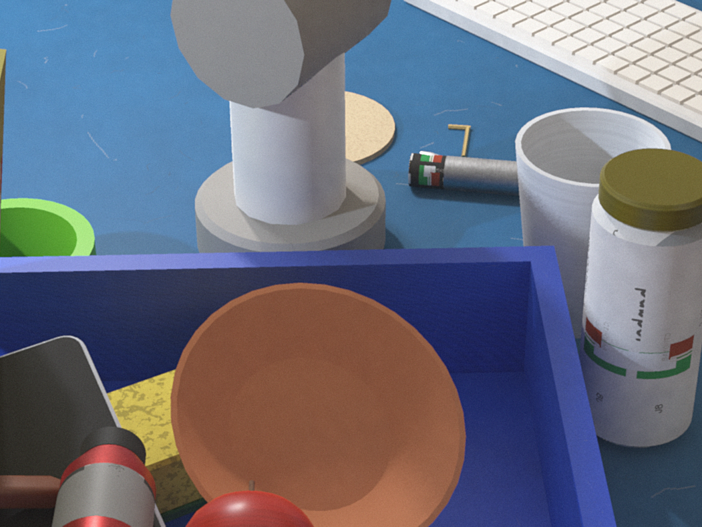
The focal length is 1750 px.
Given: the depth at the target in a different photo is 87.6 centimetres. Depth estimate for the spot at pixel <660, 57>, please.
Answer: I'd say 120.4 centimetres.
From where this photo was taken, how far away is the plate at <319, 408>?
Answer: Looks like 83.1 centimetres.
